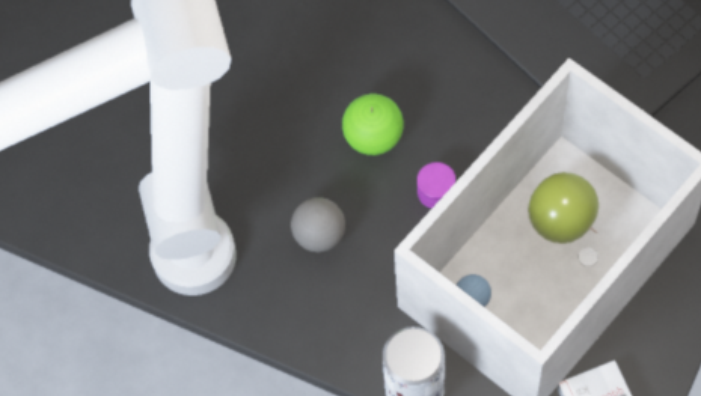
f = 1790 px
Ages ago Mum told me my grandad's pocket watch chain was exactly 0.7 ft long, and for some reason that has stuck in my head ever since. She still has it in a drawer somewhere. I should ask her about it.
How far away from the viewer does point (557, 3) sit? Approx. 7.2 ft.
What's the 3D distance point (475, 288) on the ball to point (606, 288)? Approx. 0.6 ft.
